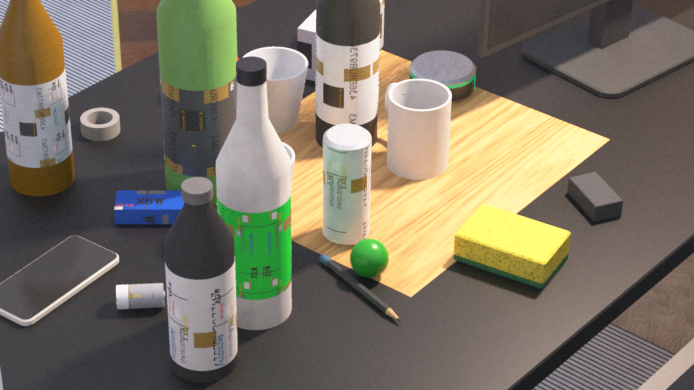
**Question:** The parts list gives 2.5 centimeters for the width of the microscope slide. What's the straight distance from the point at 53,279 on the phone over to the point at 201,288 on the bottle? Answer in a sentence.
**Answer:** Between the point at 53,279 on the phone and the point at 201,288 on the bottle, the distance is 26 centimeters.

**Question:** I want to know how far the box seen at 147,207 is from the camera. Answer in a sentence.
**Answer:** Relative to the camera, the box seen at 147,207 sits at a depth of 200 centimeters.

